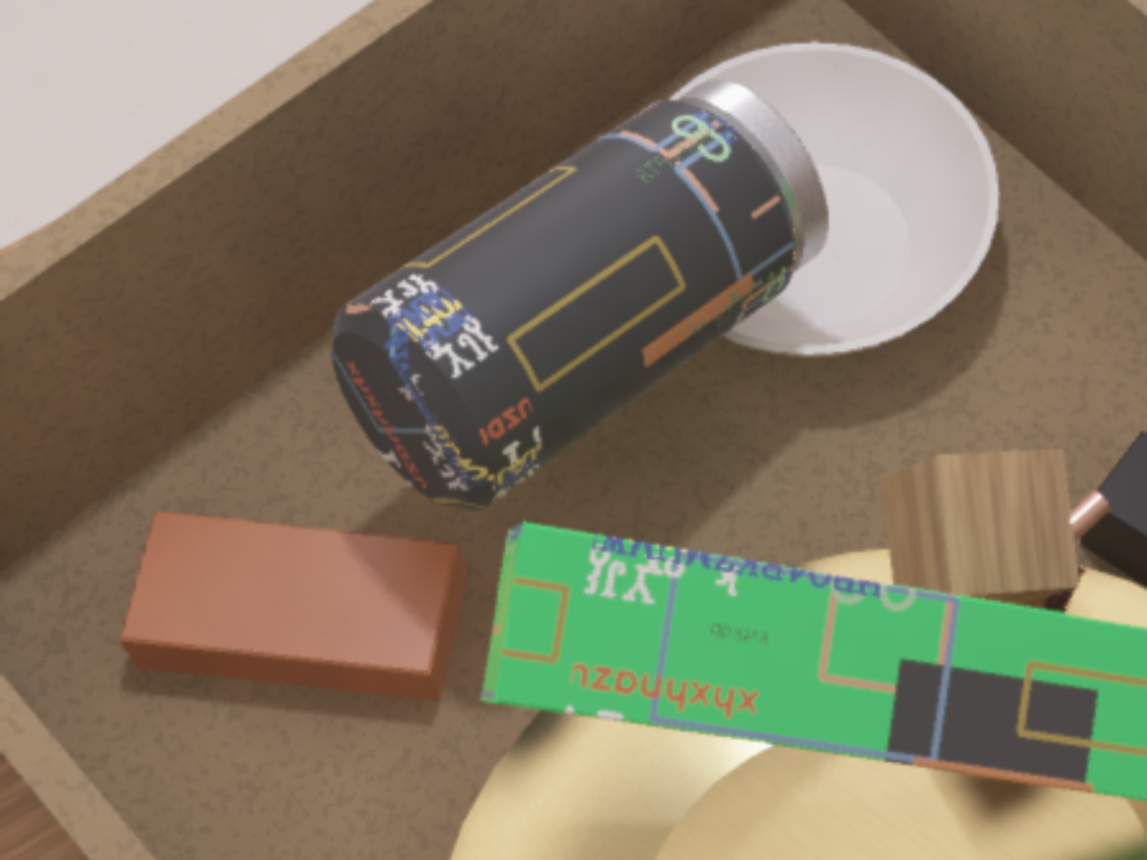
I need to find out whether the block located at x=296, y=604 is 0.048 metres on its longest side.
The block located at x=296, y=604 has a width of 0.048 metres.
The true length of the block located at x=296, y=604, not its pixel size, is 0.1 metres.
